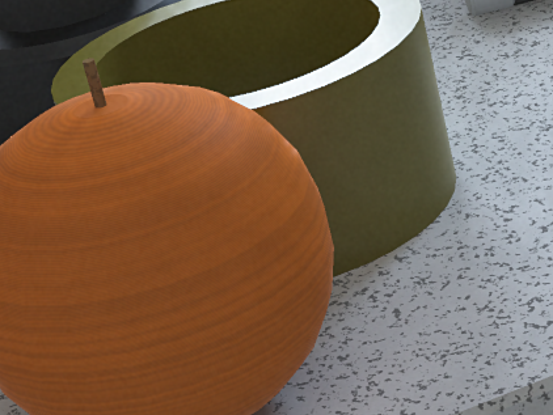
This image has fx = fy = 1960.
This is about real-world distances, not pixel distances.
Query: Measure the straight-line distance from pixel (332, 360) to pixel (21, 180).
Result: Approximately 8.9 cm.
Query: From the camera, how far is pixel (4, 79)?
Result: Approximately 58.4 cm.
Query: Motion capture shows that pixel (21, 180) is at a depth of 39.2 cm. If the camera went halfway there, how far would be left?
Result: 19.6 cm.
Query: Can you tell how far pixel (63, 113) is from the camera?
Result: Approximately 40.6 cm.
